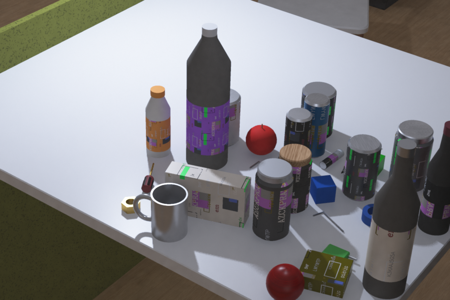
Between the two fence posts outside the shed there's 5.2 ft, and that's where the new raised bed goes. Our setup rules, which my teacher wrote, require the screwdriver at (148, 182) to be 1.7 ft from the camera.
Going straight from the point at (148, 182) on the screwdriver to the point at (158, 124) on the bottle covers 0.4 ft.
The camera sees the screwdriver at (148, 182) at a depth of 6.1 ft.
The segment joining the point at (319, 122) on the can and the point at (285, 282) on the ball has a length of 1.5 ft.
